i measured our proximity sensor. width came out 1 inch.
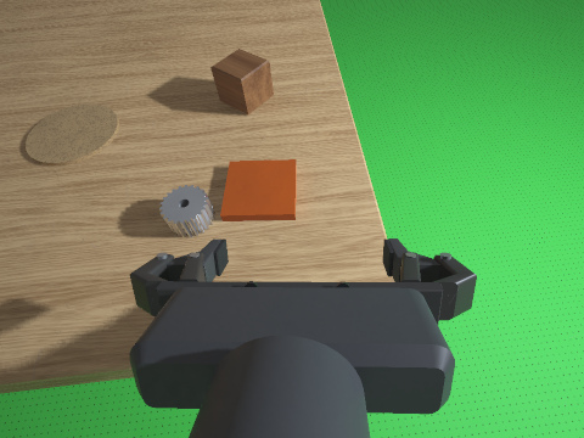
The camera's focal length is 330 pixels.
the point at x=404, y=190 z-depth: 50 inches
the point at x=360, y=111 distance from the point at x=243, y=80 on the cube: 53 inches
